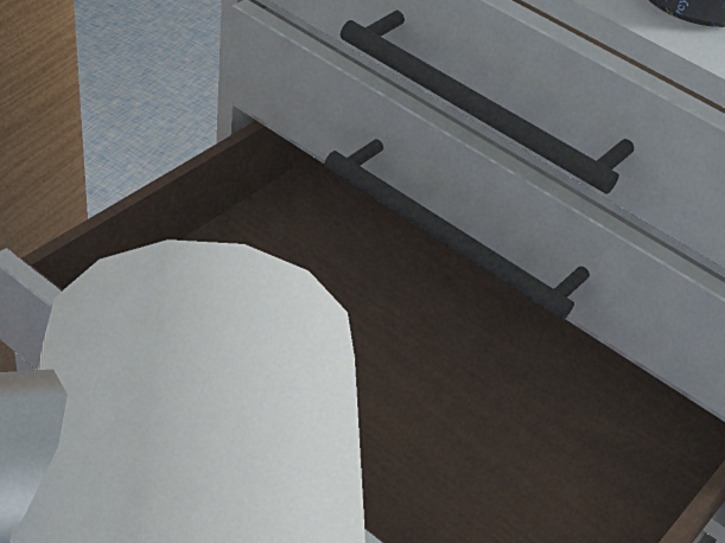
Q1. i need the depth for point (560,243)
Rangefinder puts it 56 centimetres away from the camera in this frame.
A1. 56 centimetres

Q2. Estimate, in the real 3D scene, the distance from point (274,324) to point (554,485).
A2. 32.9 centimetres

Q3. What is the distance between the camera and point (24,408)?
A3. 29.2 centimetres

